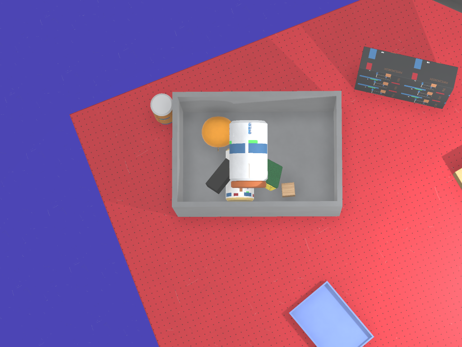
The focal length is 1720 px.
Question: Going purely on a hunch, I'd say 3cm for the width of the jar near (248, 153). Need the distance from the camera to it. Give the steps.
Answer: Real size ≈ 8.6 cm
Edges: (229, 154), (267, 154)
Apparent size = 267 − 229 = 38 px
Distance from the camera = focal length × real size / apparent size = 1720 × 8.6 / 38 = 389.3 cm
